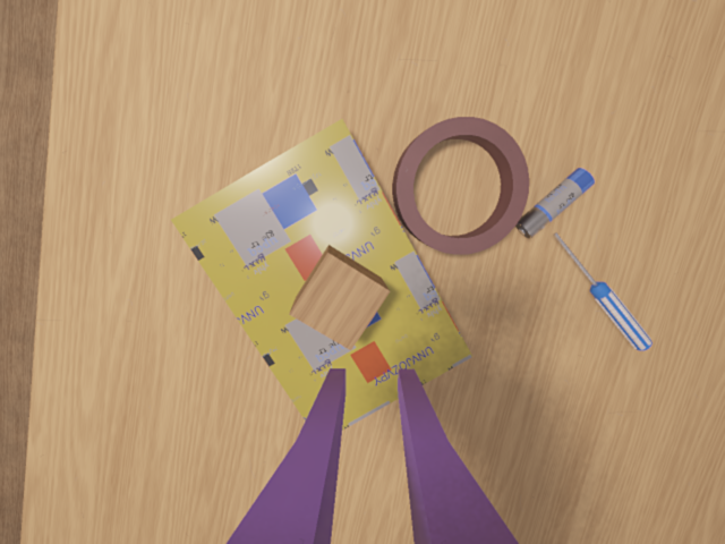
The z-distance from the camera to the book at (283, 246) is 11.5 inches.
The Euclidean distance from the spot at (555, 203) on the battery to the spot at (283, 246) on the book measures 8.3 inches.
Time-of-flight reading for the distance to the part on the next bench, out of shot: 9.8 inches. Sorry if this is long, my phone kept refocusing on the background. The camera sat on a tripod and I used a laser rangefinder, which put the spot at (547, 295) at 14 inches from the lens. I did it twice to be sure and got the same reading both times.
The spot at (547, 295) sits 14 inches from the camera.
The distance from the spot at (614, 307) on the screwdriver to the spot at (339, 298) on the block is 9.6 inches.
